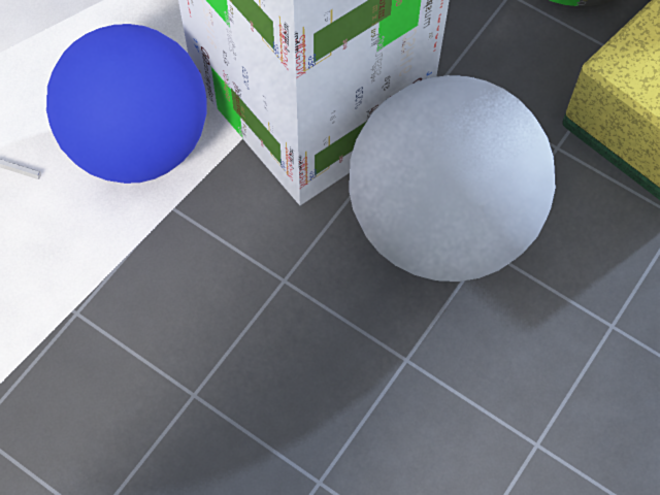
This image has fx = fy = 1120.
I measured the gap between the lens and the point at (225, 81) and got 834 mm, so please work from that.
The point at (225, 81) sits 834 mm from the camera.
